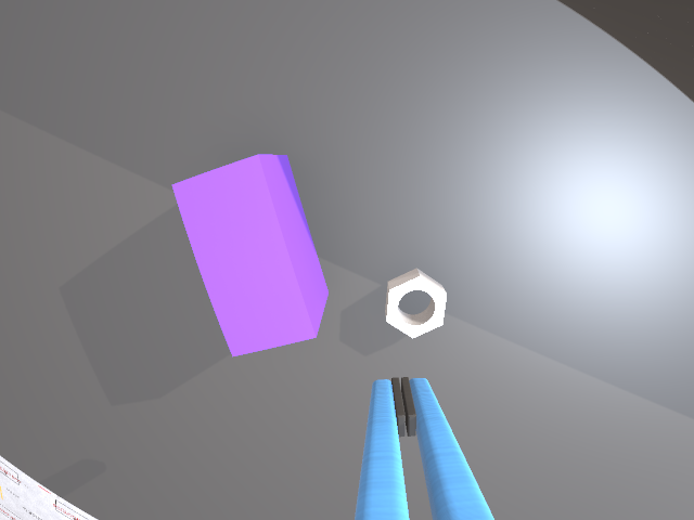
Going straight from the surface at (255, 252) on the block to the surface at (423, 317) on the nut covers 110 millimeters.
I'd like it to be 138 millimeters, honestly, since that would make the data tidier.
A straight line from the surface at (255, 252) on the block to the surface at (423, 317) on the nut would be 110 millimeters long.
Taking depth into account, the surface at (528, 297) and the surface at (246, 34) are 230 millimeters apart.
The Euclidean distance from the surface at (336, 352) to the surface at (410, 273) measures 68 millimeters.
